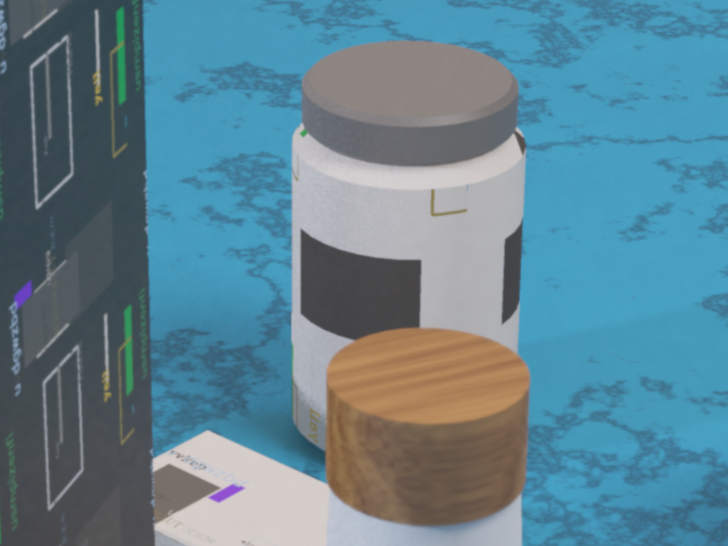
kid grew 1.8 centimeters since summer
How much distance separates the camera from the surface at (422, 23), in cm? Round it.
Measured from the camera, the surface at (422, 23) is 119 centimeters away.

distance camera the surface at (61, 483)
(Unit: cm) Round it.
Along the camera's viewing axis, the surface at (61, 483) is 56 centimeters out.

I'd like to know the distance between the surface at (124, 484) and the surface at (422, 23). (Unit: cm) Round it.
A straight line from the surface at (124, 484) to the surface at (422, 23) would be 63 centimeters long.

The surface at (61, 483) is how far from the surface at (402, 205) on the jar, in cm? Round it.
The segment joining the surface at (402, 205) on the jar and the surface at (61, 483) has a length of 27 centimeters.

